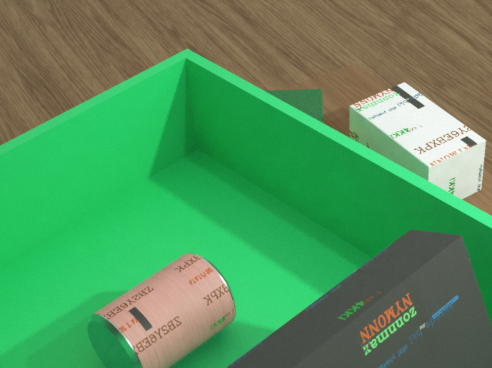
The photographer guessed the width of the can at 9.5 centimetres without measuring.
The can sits 88.5 centimetres from the camera.
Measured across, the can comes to 7.2 centimetres.
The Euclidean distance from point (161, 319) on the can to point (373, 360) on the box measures 20.4 centimetres.
